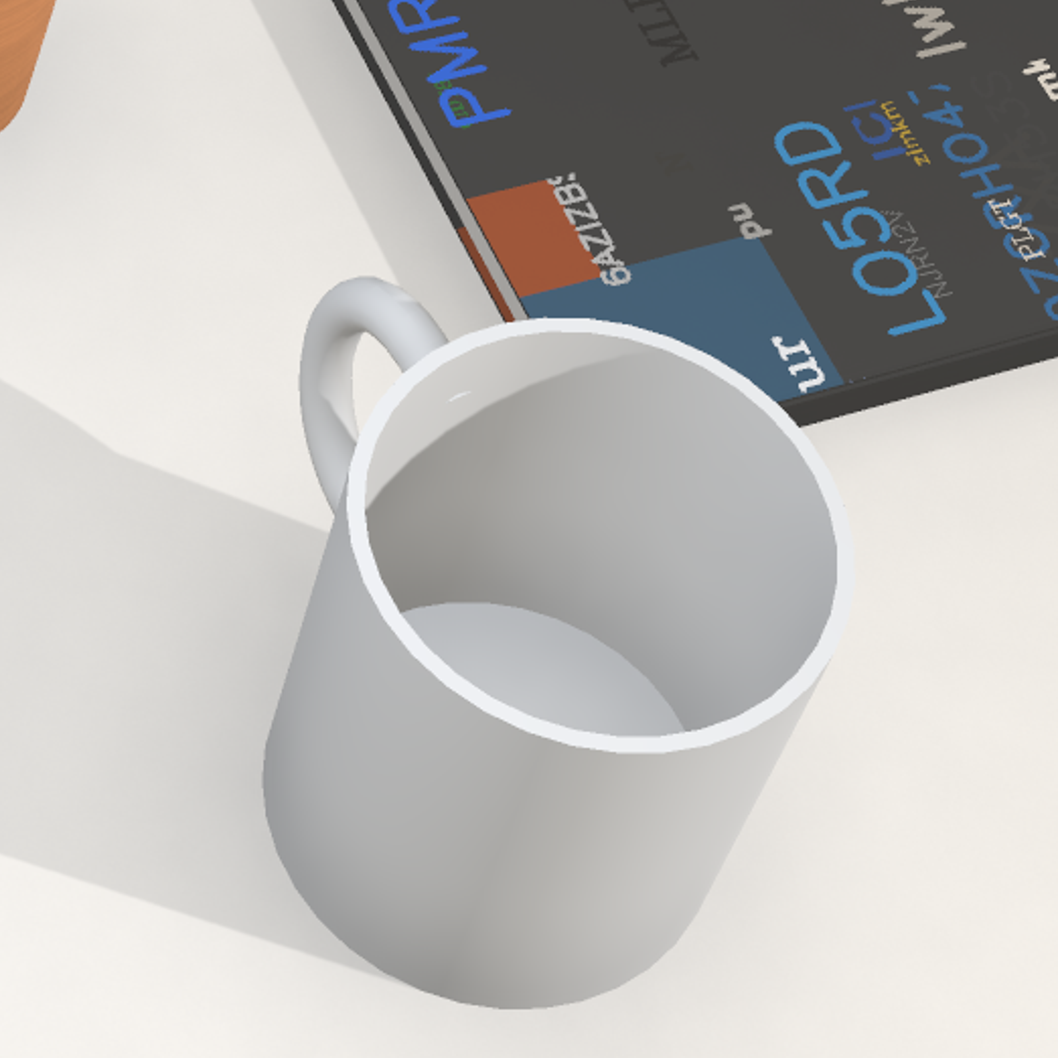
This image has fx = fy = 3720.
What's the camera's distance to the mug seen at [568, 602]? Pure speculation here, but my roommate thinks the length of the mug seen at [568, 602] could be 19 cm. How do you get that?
Actual size ≈ 12.4 cm
Edges: (477, 1003), (605, 322)
Size in pixels = √((605 - 477)² + (1003 - 322)²) = 693 px
Distance = focal length · actual size / size in pixels = 3720 · 12.4 / 693 = 66.6 cm
